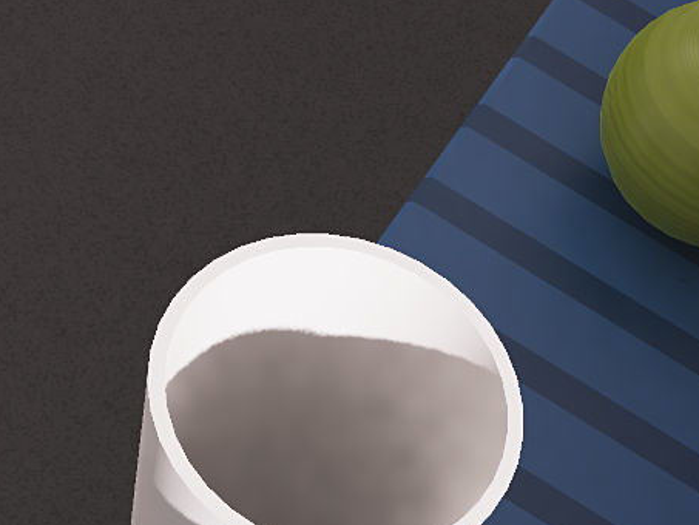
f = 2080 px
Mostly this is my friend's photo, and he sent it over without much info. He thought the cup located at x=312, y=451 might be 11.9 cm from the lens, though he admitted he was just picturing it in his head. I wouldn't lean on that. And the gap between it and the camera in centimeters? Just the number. 44.7
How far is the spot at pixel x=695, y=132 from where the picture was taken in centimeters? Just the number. 51.7
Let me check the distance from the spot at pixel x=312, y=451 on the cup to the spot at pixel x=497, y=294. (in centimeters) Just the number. 10.7
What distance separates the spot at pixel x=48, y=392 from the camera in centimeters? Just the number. 150
